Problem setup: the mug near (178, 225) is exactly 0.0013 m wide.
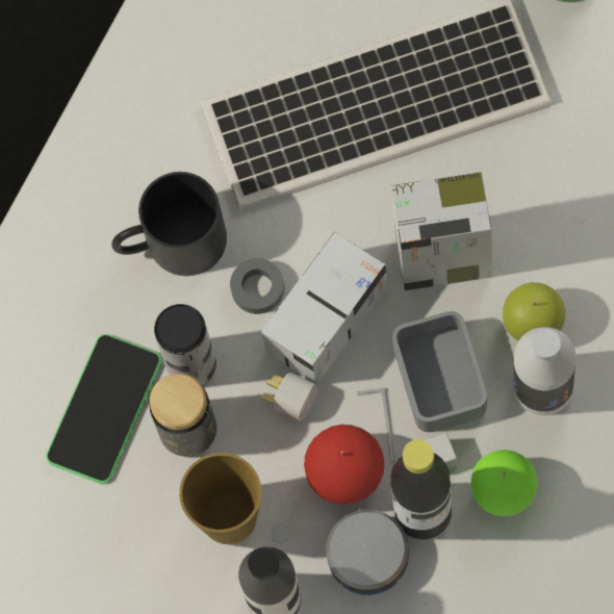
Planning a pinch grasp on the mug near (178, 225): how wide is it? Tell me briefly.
That 0.0013 m doesn't fit this picture. I'd estimate 0.1 m.
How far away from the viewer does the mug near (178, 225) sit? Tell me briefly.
3.35 m or so.
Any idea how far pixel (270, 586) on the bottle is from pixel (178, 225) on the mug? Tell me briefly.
I'd say 0.46 m.
